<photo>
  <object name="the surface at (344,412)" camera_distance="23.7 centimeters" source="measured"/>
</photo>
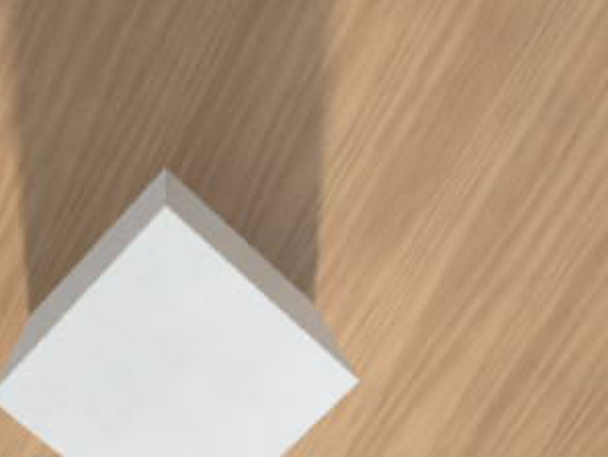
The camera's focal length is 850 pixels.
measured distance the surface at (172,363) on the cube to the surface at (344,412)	8.1 centimeters
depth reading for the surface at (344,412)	23.7 centimeters
